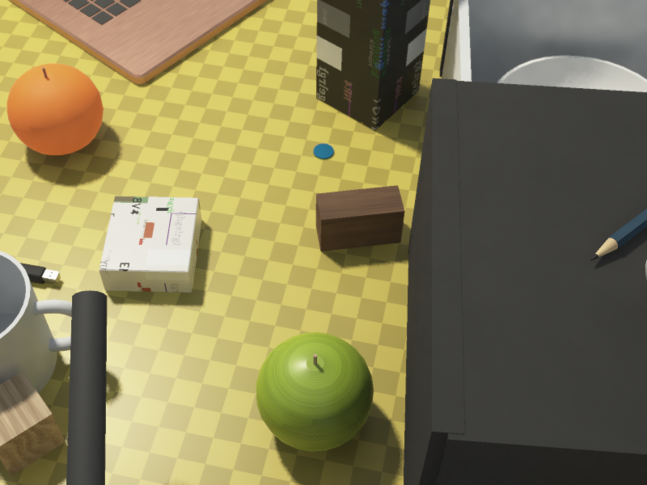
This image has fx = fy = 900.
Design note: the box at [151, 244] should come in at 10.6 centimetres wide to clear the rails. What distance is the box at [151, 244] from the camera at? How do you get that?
Actual span ~ 7.4 cm
Opposite edges: (105, 243), (197, 245)
Span in pixels = sqrt((197 - 105)**2 + (245 - 243)**2) = 92 px
Distance = focal length * actual span / span in pixels = 900 * 7.4 / 92 = 72.4 cm
